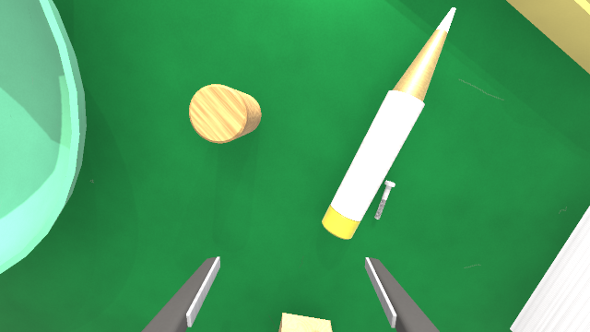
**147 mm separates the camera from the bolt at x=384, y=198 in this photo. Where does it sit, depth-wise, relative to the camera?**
147 mm.

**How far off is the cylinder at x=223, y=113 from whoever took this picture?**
~96 mm.

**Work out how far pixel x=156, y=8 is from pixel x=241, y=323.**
~205 mm.

